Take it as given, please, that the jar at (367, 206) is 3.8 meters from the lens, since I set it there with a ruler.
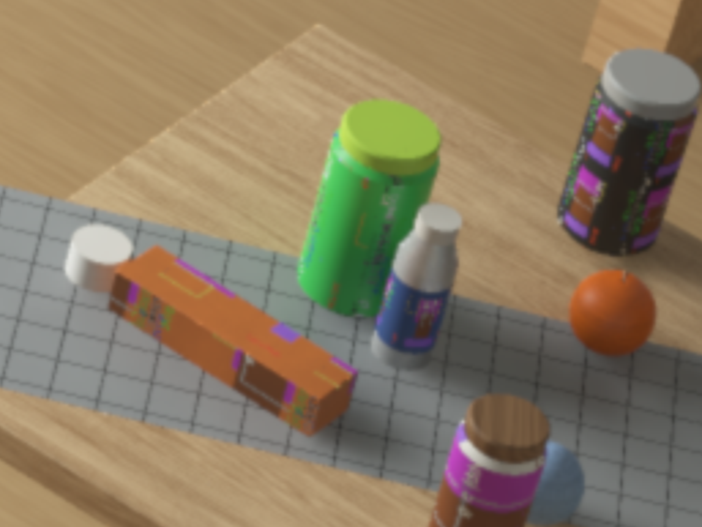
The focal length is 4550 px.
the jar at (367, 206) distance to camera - 3.8 meters.
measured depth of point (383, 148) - 3.78 meters.
